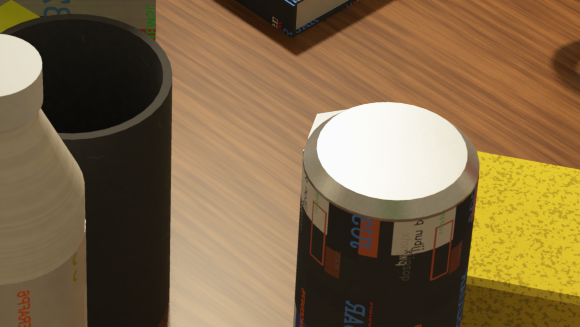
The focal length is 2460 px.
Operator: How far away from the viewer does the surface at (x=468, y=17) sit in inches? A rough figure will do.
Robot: 40
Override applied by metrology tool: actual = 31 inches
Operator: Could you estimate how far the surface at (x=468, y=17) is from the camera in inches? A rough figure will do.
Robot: 31
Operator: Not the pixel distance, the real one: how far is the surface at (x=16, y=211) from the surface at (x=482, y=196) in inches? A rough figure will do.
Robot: 6
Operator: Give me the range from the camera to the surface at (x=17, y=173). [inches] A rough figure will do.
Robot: 22
